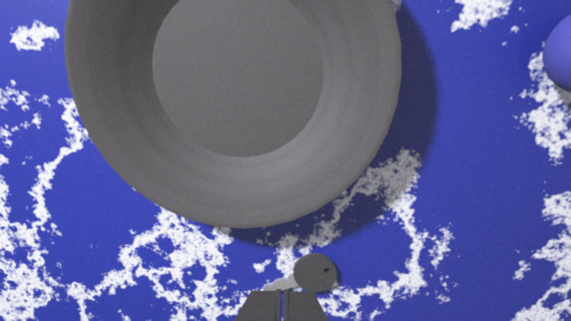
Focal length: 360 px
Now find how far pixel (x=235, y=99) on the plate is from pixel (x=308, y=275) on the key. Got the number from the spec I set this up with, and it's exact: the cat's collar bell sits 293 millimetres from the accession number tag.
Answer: 119 millimetres
